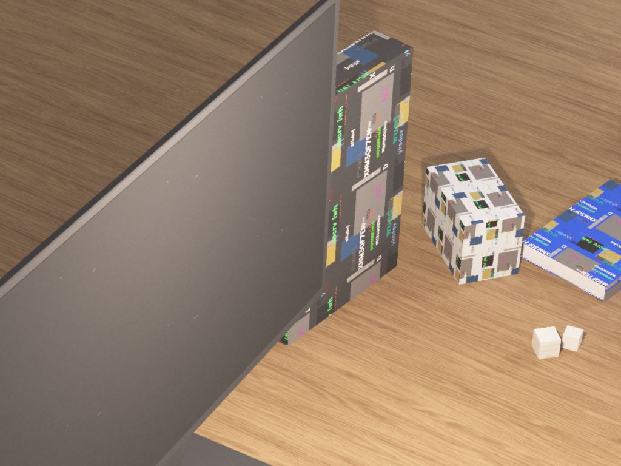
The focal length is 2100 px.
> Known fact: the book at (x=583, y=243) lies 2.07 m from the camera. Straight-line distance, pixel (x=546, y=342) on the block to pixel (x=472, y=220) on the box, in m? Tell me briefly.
0.14 m
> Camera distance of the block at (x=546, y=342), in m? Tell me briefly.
It's 1.94 m away.
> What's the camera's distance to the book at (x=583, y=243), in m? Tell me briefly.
Depth: 2.07 m.
